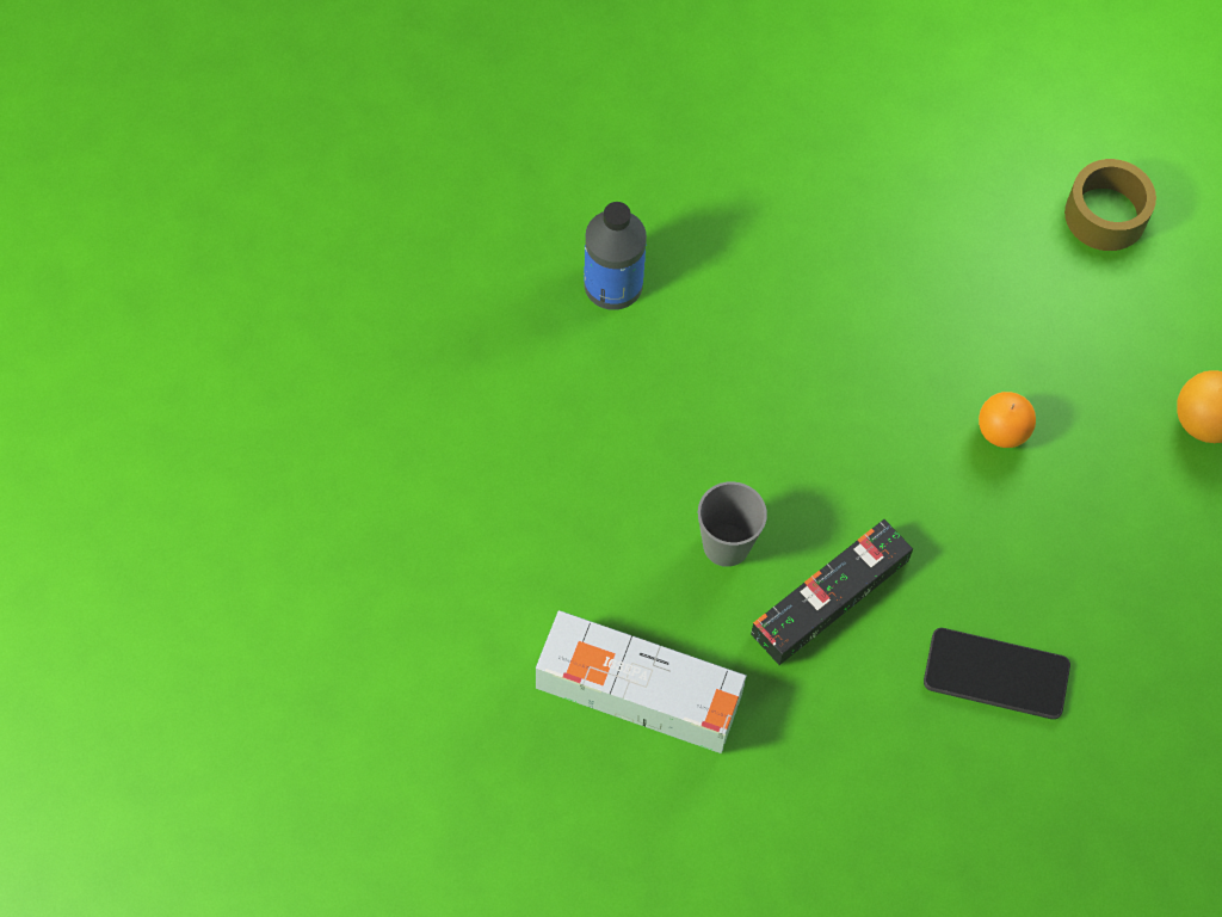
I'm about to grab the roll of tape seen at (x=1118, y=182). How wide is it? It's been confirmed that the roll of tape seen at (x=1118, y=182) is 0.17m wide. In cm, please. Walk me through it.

Physical span ~ 17.0 cm (given)
Answer: 17.0 cm
